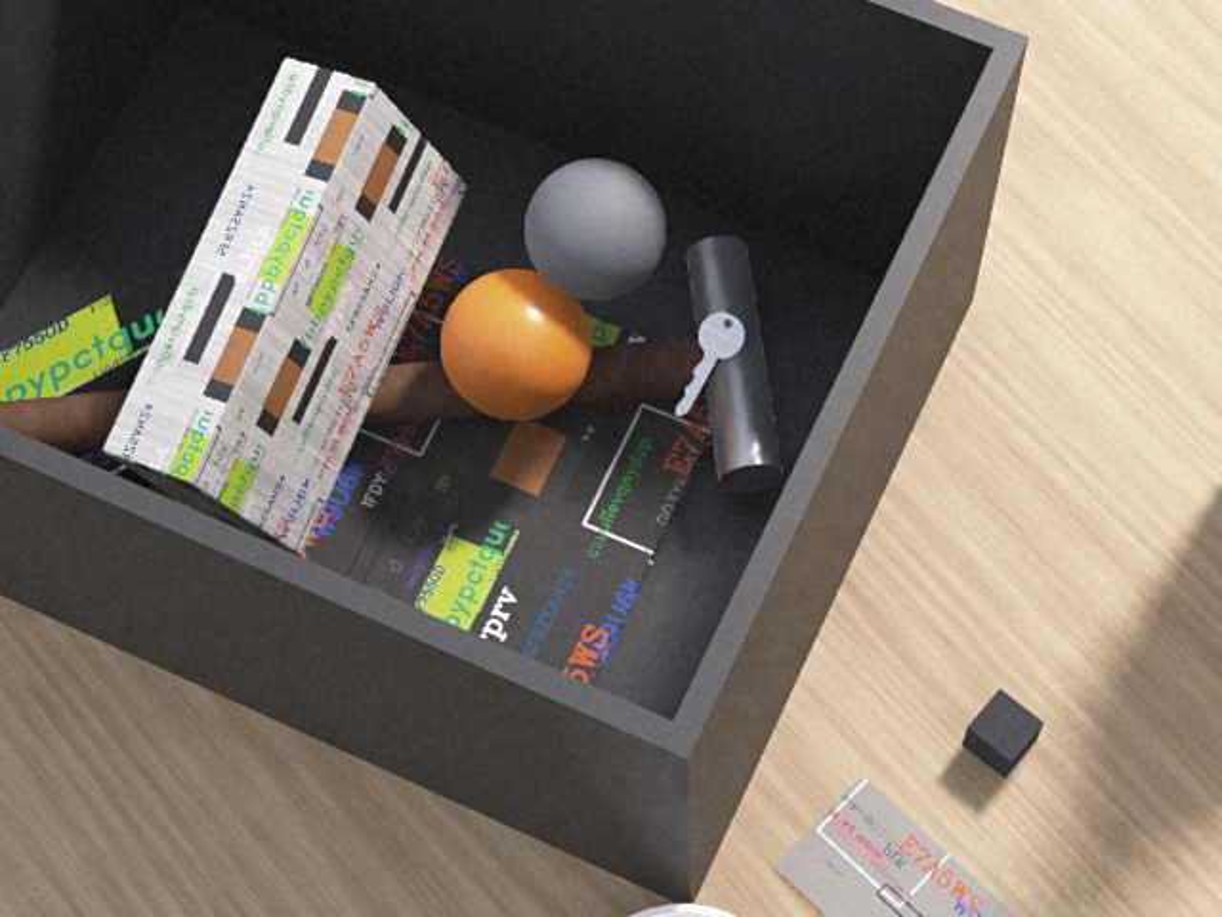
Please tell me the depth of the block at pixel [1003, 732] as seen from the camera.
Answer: 108.4 centimetres.
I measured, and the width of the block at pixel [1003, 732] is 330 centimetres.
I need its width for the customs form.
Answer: It looks closer to 2.5 centimetres, so I'd double-check that 330 centimetres.
